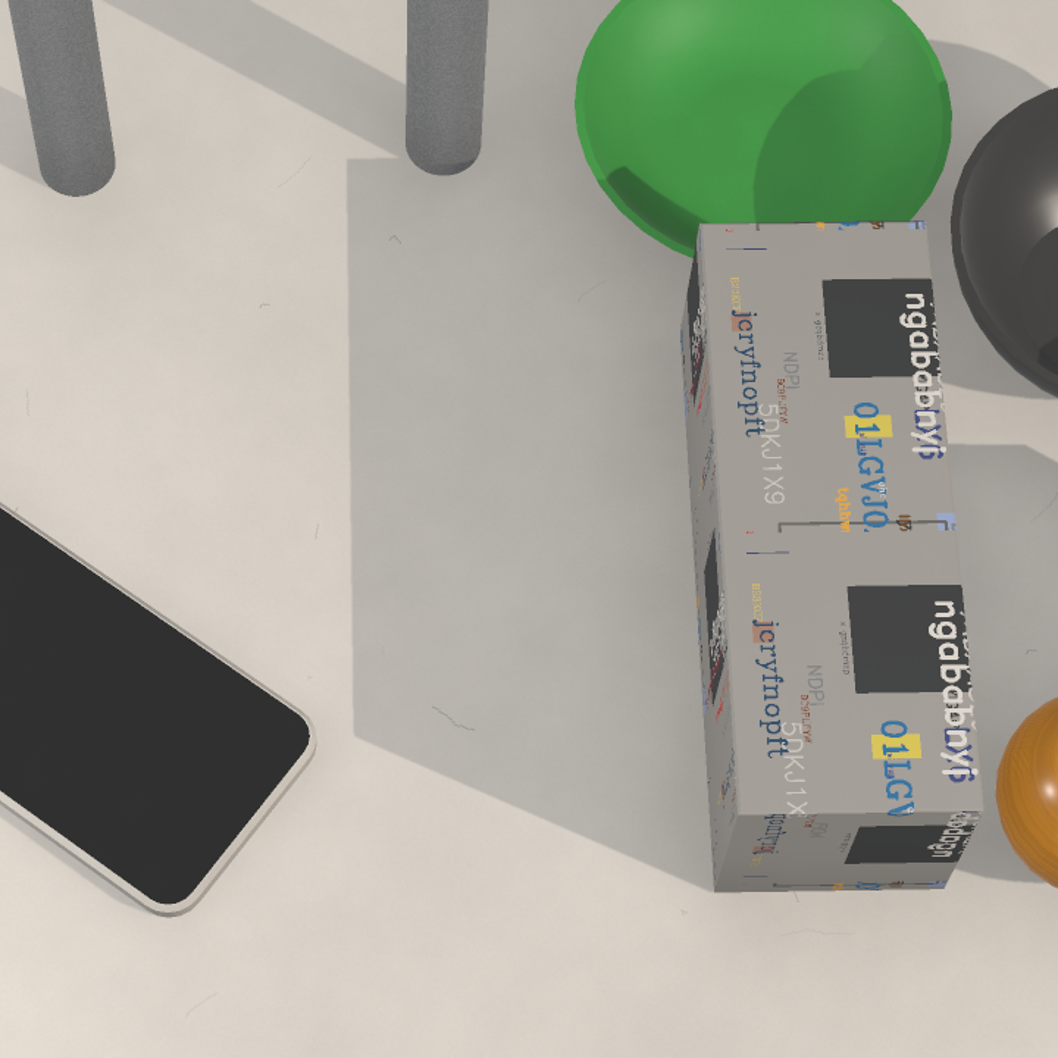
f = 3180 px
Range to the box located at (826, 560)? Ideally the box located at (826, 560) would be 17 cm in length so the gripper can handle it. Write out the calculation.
True size ≈ 20.1 cm
Opposite edges: (810, 223), (851, 889)
Size in the image = √((851 − 810)² + (889 − 223)²) = 667 px
Distance = focal length × true size / size in the image = 3180 × 20.1 / 667 = 95.8 cm
